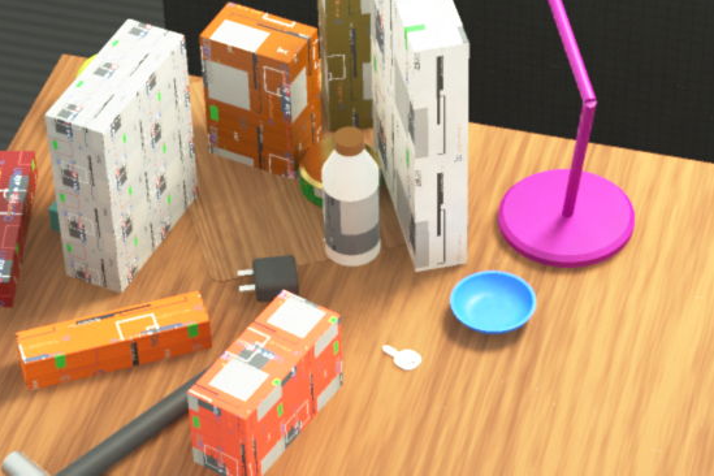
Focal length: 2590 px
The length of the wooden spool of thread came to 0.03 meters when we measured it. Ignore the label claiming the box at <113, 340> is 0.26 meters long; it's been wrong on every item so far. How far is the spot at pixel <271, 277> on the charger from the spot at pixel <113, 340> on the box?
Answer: 0.18 meters.
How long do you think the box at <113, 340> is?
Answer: 0.19 meters.
